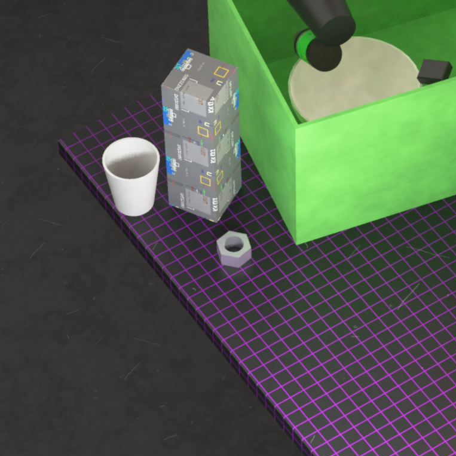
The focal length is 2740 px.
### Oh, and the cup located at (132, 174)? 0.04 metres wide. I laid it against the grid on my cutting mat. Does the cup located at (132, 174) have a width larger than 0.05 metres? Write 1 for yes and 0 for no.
0

